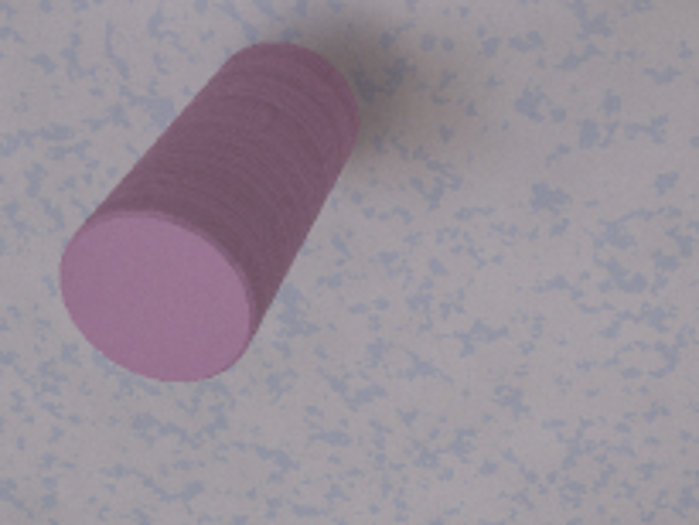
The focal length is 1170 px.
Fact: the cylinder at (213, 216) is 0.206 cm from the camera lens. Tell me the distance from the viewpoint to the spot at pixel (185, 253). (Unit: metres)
The spot at pixel (185, 253) sits about 0.204 meters away.
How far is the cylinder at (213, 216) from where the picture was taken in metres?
About 0.206 meters, going by the photo. Is 0.206 cm a typo?
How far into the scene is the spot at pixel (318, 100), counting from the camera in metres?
That's 0.256 meters.
